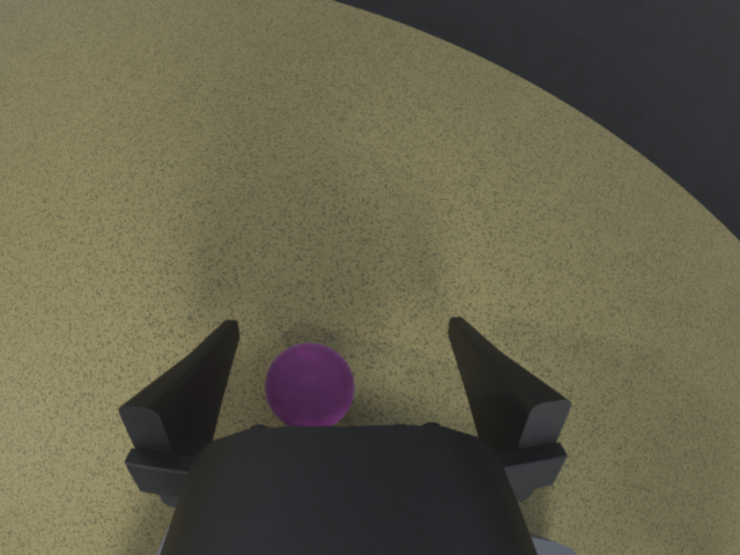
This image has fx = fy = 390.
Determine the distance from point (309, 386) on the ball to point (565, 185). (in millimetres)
Going straight from point (309, 386) on the ball to point (565, 185) covers 201 millimeters.
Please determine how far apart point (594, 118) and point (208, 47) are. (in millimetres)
Between point (594, 118) and point (208, 47), the distance is 505 millimeters.
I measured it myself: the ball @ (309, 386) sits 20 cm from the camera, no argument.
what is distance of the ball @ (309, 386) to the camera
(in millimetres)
The ball @ (309, 386) sits 200 millimeters from the camera.
